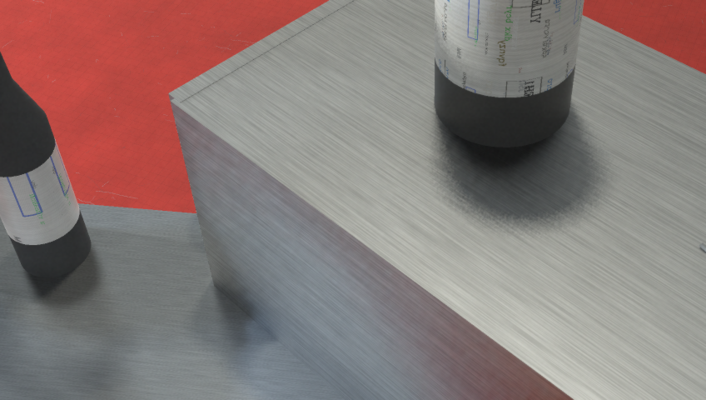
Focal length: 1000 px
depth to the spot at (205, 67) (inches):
40.2
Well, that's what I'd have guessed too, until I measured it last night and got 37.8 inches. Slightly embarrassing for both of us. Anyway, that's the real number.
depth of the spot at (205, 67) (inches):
37.8
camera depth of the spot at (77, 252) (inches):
30.6
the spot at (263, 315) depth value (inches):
28.2
